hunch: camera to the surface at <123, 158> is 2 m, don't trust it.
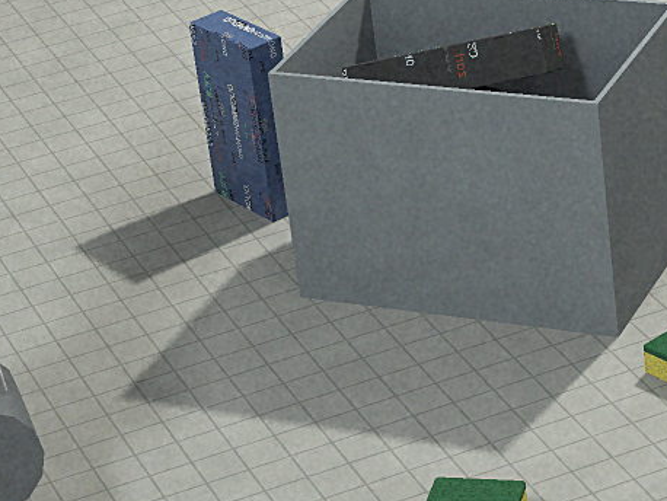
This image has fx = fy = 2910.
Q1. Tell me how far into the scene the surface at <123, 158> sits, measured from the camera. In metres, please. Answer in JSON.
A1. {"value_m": 2.87}

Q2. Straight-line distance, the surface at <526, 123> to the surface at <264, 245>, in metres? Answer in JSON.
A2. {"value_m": 0.38}

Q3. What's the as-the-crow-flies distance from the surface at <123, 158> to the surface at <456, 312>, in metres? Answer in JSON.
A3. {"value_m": 0.49}

